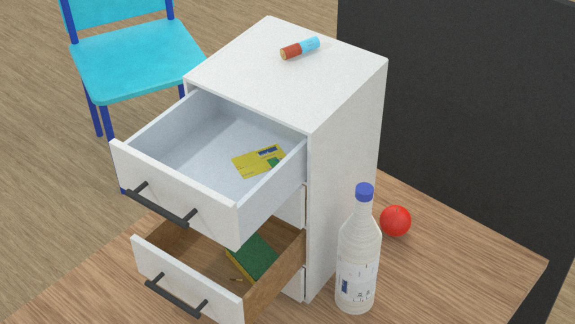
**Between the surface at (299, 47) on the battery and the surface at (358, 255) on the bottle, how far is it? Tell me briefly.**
Roughly 368 mm.

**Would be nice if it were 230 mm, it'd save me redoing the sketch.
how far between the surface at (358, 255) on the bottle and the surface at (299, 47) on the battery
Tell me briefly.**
Roughly 368 mm in a straight line.

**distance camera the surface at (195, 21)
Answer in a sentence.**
That's 3484 mm.

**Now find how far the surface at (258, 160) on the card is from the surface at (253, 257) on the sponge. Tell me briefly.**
About 194 mm.

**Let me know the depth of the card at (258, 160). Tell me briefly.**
Depth: 1093 mm.

